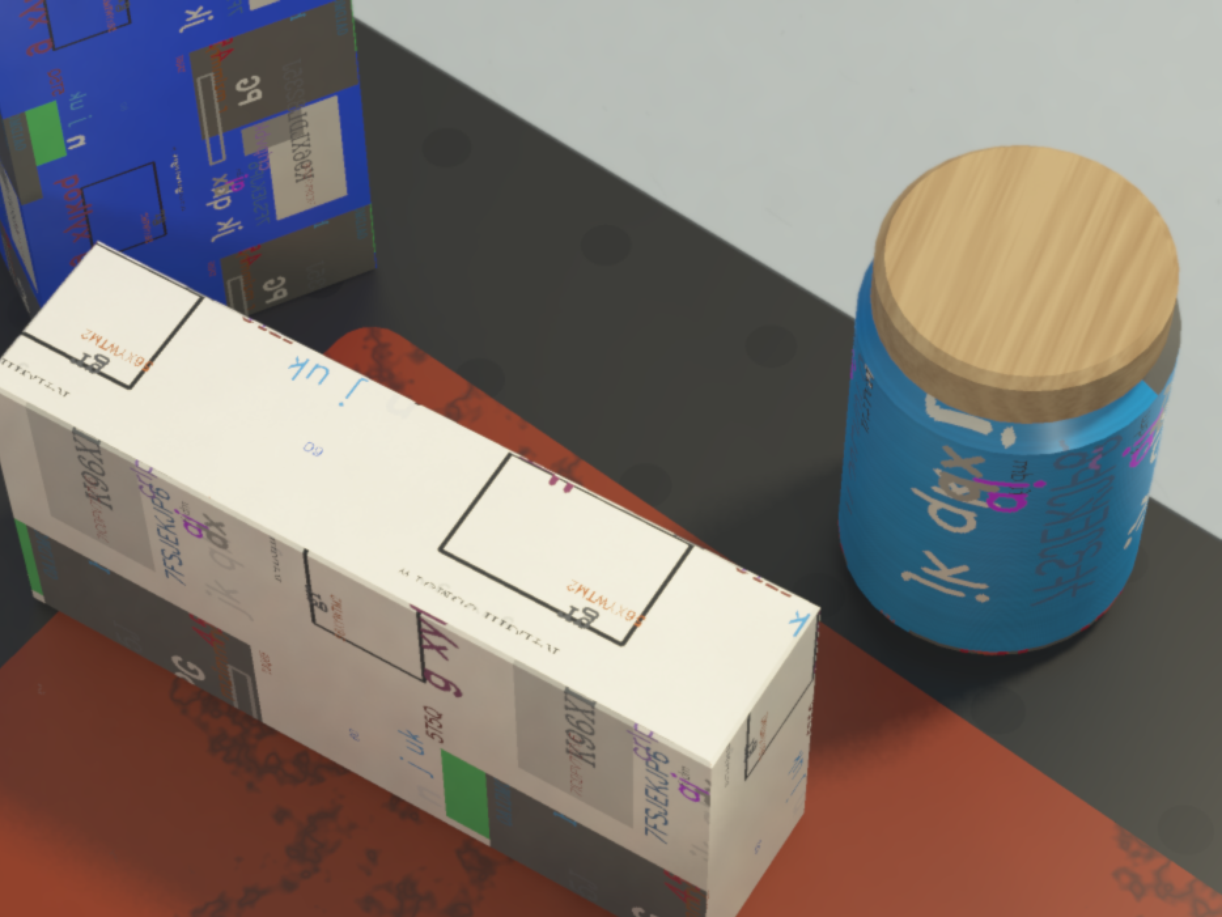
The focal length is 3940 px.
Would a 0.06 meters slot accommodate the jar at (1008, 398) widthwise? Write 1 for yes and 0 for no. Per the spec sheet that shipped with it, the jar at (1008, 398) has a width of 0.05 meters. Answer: 1
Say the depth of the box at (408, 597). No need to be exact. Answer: around 0.61 meters
